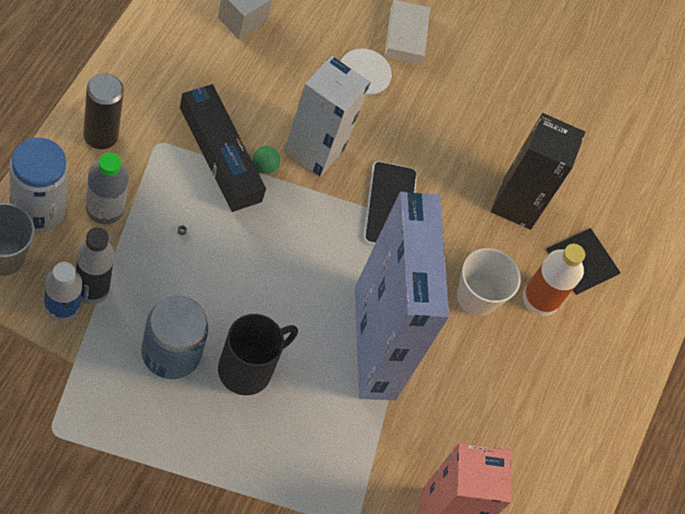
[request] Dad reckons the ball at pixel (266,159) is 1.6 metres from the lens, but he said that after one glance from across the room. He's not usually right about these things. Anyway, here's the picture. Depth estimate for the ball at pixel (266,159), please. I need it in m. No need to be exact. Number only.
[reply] 2.2
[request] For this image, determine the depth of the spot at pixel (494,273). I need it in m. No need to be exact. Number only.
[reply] 2.2
